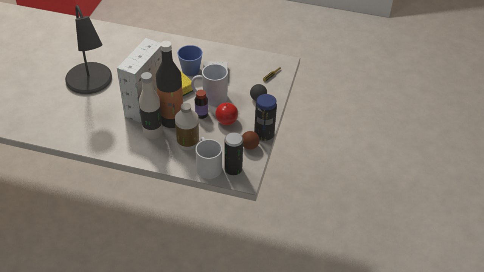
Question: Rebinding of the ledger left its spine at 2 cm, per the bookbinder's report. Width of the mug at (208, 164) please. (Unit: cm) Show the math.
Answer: Depth ≈ 174.5 cm
Edges: (196, 158), (221, 158)
Apparent span = 221 − 196 = 25 px
Focal length ≈ 620 px
Real span = depth × apparent span ÷ focal length = 174.5 × 25 ÷ 620 = 7.0 cm
